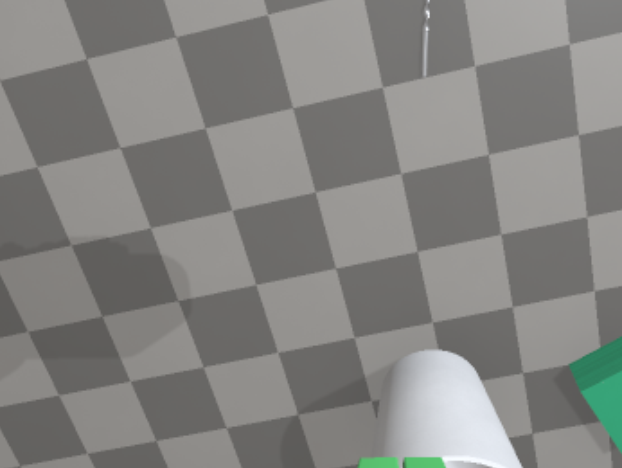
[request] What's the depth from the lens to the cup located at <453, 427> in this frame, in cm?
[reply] Approximately 37.3 cm.
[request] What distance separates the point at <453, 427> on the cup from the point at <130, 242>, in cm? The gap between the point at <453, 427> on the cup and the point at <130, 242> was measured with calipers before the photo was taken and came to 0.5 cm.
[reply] It looks closer to 20.6 cm, so I'd double-check that 0.5 cm.
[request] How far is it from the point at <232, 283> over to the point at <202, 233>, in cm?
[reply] Approximately 3.5 cm.
